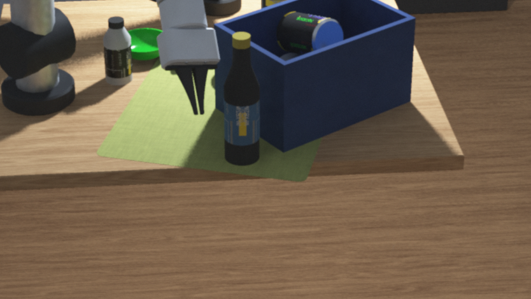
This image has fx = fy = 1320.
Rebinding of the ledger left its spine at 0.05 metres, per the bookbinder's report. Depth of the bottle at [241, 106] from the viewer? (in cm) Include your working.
Actual size ~ 5.8 cm
Edge pixels: (224, 98), (259, 98)
Size in the image = 259 - 224 = 35 px
Depth = focal length * actual size / size in the image = 1320 * 5.8 / 35 = 218.7 cm
